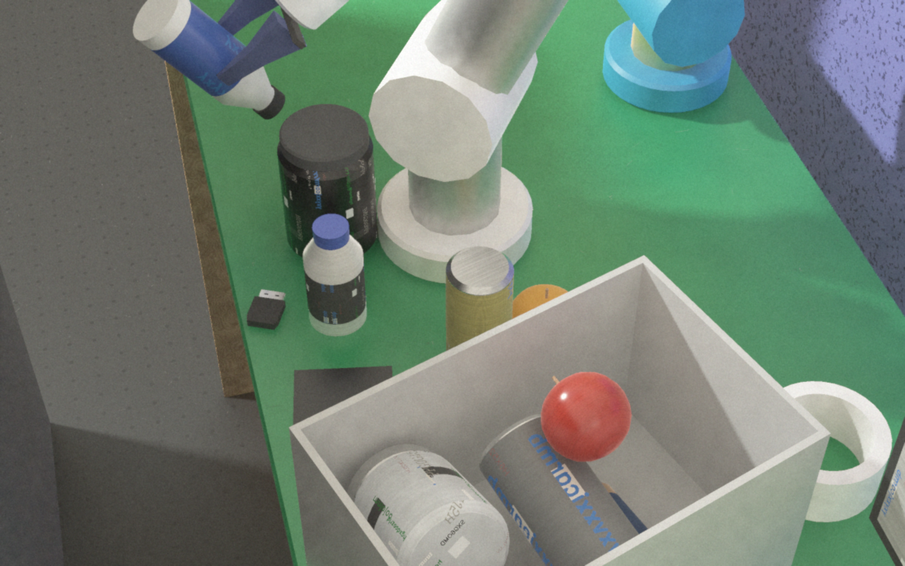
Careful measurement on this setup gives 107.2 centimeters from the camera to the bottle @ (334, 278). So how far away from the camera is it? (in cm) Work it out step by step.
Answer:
Distance from the camera ≈ 107.2 cm (your figure)
Answer: 107.2 cm
